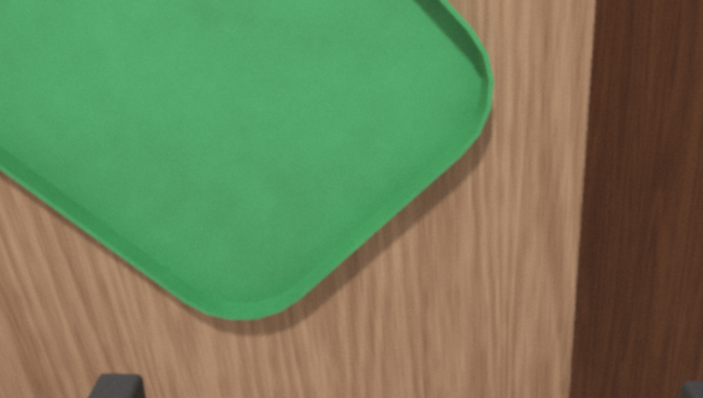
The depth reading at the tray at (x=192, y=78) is 37 cm.
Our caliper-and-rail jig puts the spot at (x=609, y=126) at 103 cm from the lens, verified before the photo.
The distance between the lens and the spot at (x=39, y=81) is 37 cm.
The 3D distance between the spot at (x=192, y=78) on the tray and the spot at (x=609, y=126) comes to 83 cm.
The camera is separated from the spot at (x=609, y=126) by 103 cm.
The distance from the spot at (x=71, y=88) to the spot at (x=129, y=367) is 21 cm.
